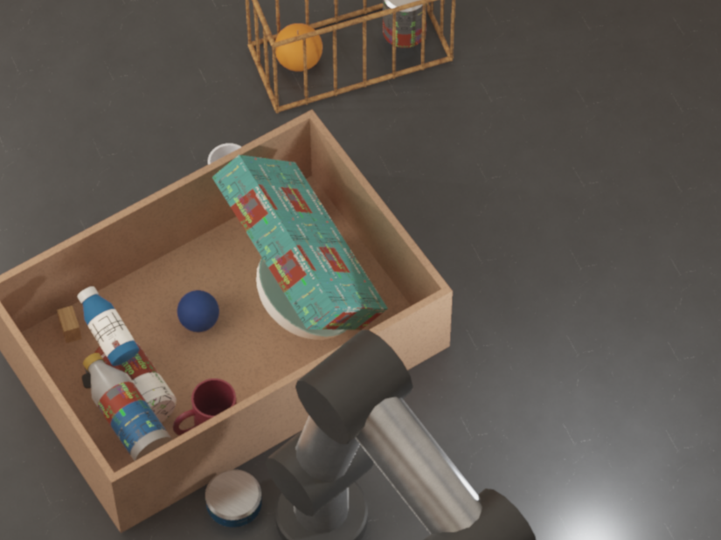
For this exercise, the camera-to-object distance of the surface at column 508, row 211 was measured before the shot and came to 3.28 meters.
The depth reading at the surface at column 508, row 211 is 3.28 meters.
